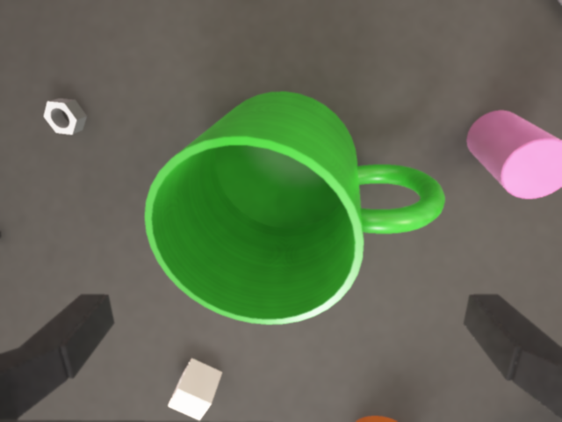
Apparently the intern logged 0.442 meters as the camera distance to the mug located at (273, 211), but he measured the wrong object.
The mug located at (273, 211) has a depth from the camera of 0.224 meters.
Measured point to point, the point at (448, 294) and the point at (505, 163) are 0.127 meters apart.
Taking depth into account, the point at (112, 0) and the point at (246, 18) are 0.073 meters apart.
